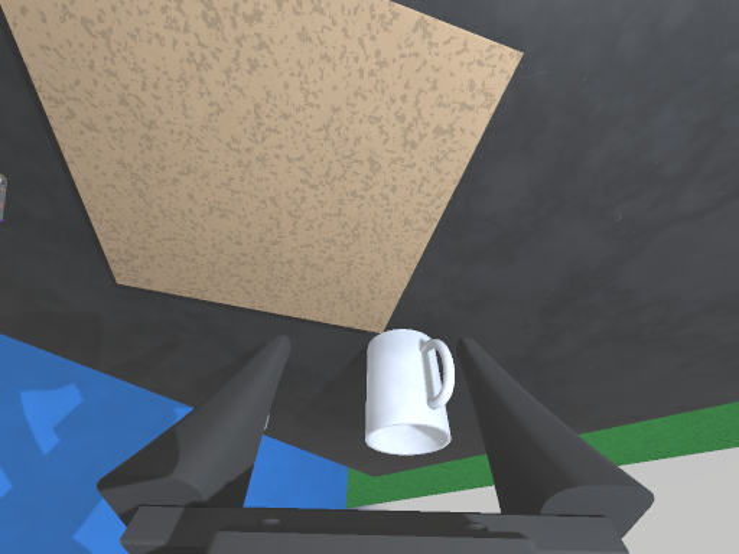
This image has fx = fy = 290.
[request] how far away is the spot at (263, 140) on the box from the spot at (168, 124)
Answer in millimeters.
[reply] 55
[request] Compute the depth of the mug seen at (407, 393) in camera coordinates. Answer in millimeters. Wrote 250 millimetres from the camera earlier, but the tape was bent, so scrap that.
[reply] 270
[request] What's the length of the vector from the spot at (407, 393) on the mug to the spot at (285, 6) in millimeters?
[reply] 283
